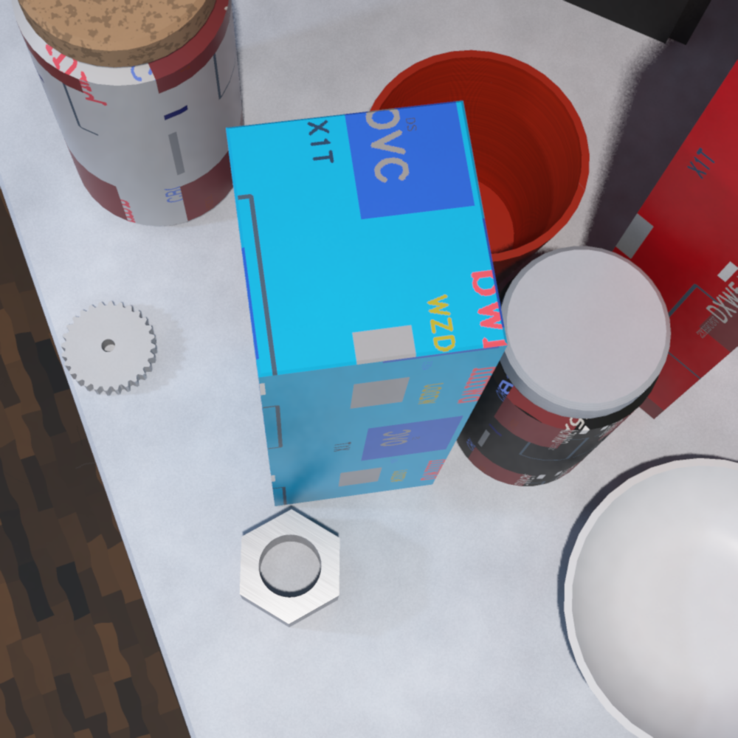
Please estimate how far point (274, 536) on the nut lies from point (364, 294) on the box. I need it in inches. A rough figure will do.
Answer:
About 8 inches
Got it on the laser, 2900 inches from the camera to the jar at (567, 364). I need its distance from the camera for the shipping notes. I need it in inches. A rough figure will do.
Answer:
I think there's been a mix-up: it looks like 17 inches, not 2900 inches.
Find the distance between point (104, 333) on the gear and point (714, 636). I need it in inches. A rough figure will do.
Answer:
About 11 inches
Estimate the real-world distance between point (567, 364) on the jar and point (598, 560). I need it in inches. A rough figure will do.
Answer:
About 5 inches
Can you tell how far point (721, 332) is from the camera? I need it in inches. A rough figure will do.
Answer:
About 18 inches
